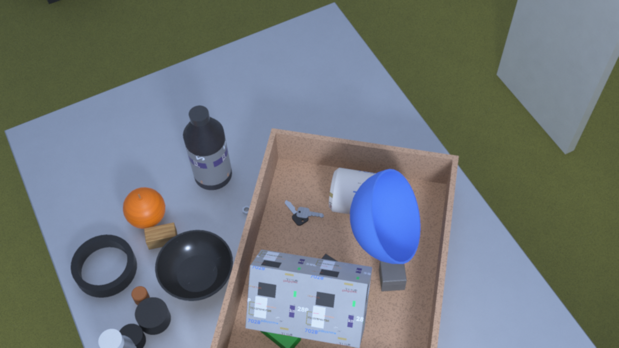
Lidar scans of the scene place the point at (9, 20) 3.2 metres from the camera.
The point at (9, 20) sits 3.2 metres from the camera.
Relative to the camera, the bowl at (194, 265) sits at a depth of 1.36 metres.
